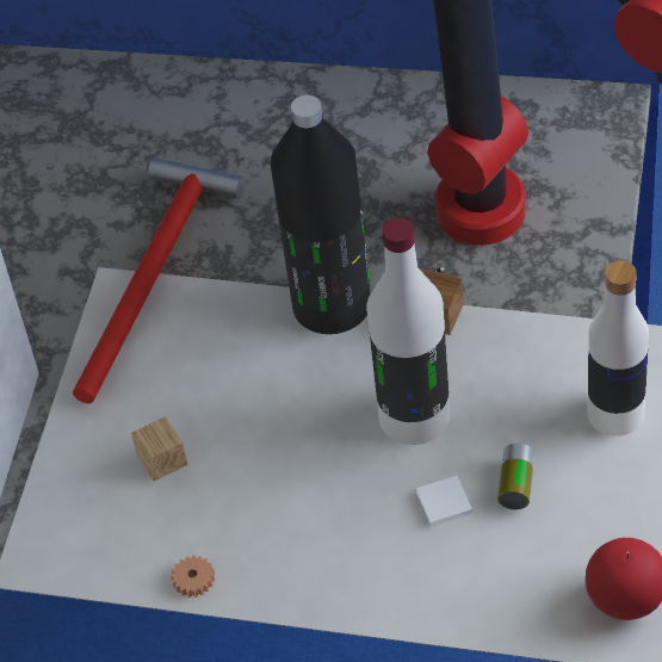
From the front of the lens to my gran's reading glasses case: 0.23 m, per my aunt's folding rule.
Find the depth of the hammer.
Roughly 2.5 m
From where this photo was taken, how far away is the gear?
Roughly 2.27 m
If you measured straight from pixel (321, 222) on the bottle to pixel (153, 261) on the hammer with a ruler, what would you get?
Roughly 0.28 m
